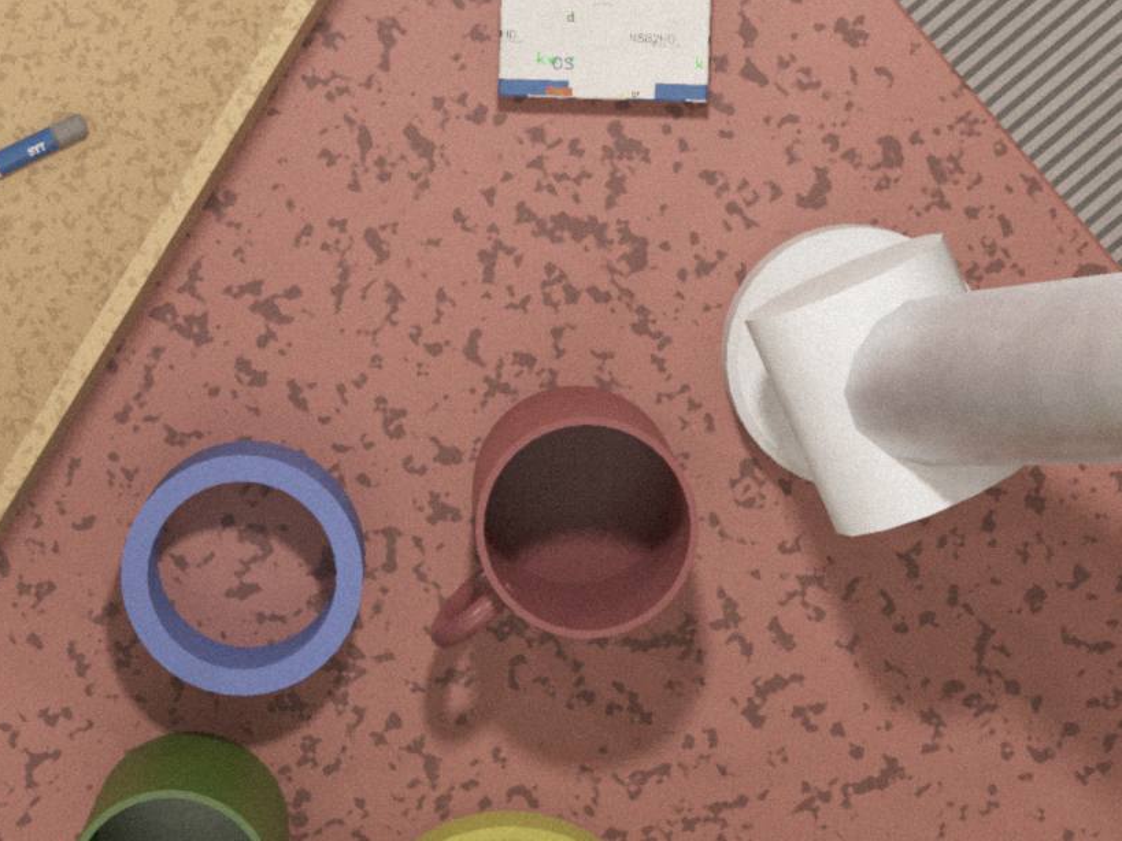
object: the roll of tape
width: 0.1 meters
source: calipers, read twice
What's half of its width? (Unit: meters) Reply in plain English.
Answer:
It works out to 0.05 meters.
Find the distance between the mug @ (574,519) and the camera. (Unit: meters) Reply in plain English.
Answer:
The depth is 1.41 meters.
